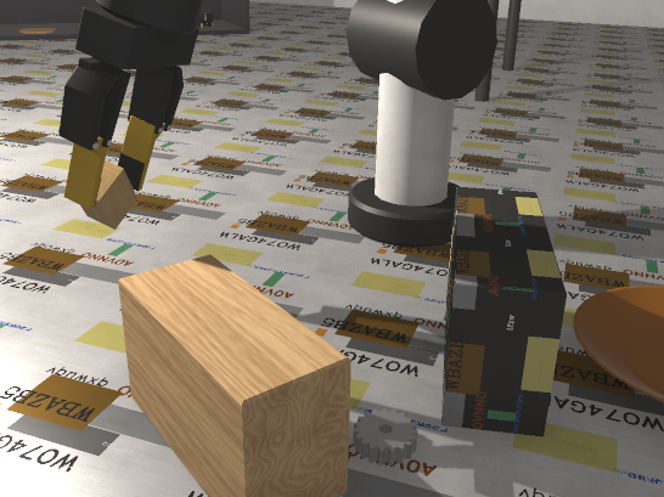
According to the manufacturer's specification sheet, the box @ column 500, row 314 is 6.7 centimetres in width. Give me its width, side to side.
6.7 centimetres wide.
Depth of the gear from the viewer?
The depth is 41.3 centimetres.
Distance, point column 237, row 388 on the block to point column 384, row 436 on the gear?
I get 12.6 centimetres.
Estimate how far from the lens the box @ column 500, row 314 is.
40.5 centimetres.
